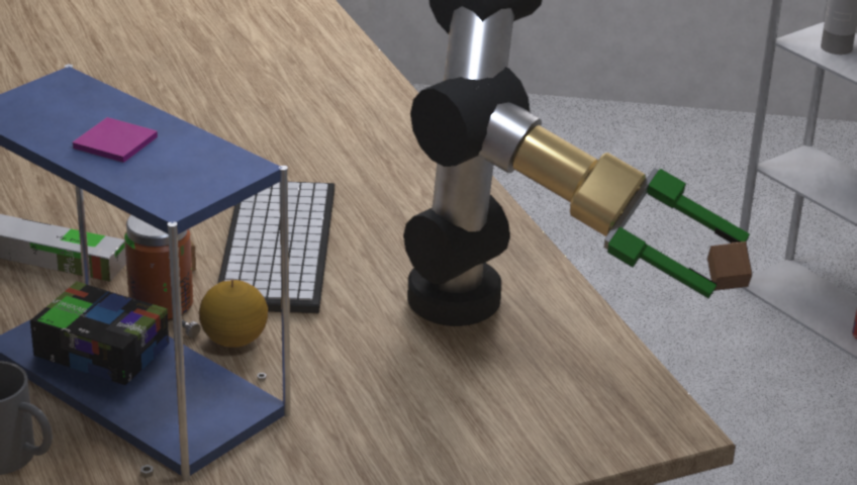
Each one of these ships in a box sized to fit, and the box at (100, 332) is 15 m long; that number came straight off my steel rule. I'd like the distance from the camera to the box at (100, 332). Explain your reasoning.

15 m can't be right, so I'll go by the picture.
Actual span ≈ 14.6 cm
Edge pixels: (38, 313), (160, 351)
Apparent span = √((160 - 38)² + (351 - 313)²) = 128 px
Focal length ≈ 1780 px
Distance = focal length × actual span / apparent span = 1780 × 14.6 / 128 = 203.0 cm
